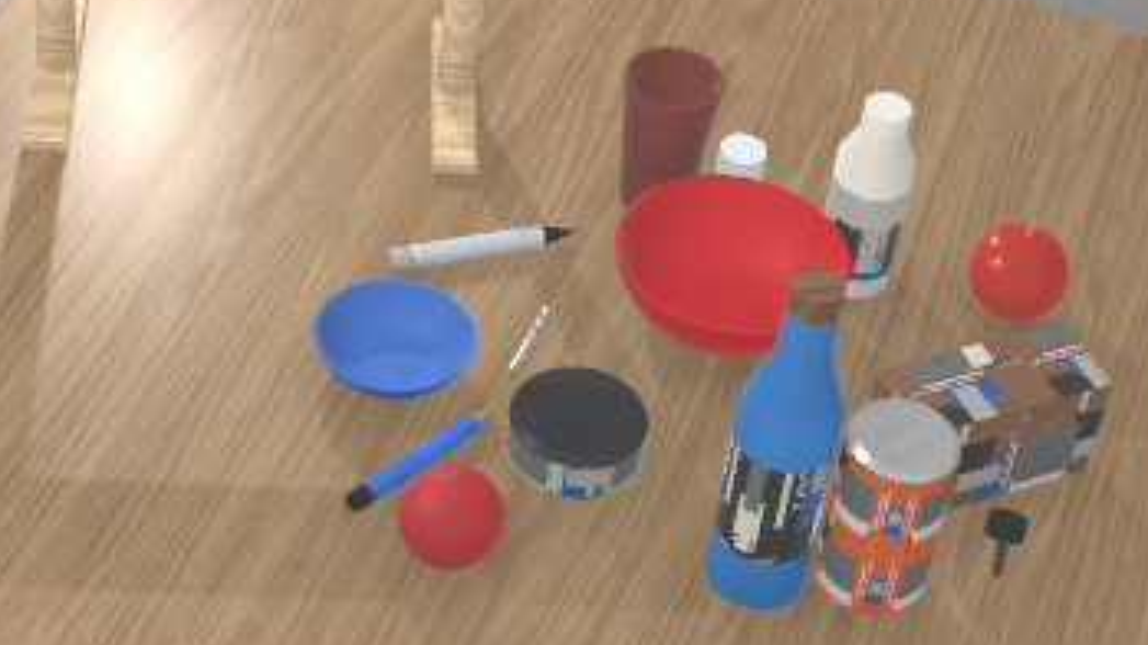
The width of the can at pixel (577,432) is 8 cm.
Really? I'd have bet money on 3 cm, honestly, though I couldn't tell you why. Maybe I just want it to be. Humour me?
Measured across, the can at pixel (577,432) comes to 8 cm.
